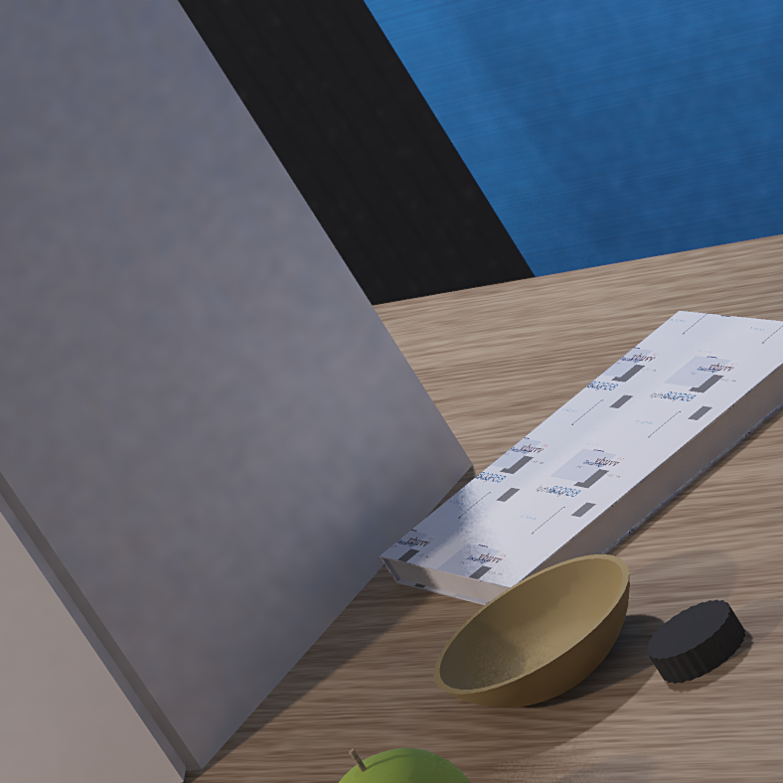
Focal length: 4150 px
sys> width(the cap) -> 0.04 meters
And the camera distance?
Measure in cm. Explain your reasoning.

Real size ≈ 4.0 cm (as stated)
Edges: (656, 666), (735, 616)
Apparent size = √((735 − 656)² + (666 − 616)²) = 93 px
Distance = focal length × real size / apparent size = 4150 × 4.0 / 93 = 178.5 cm
